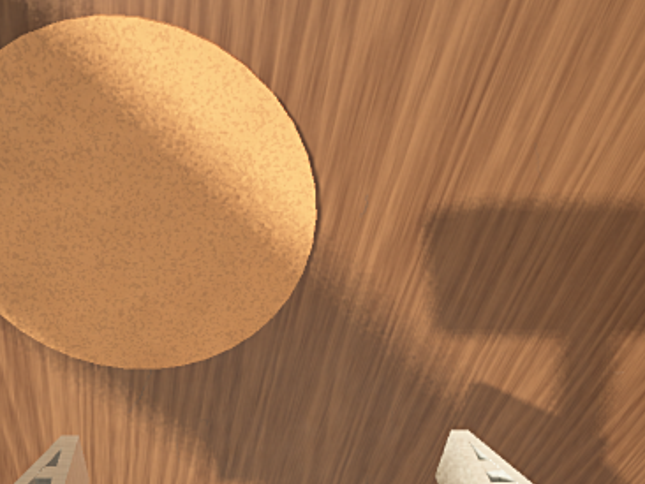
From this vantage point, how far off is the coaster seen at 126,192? 5.3 inches
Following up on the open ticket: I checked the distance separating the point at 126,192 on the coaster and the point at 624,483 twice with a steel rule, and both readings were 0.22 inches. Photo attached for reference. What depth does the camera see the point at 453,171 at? 6.1 inches
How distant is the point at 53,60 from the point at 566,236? 5.8 inches
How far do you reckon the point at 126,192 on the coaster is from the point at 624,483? 0.22 inches can't be right. It looks like about 9.2 inches.
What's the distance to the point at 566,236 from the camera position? 6.8 inches
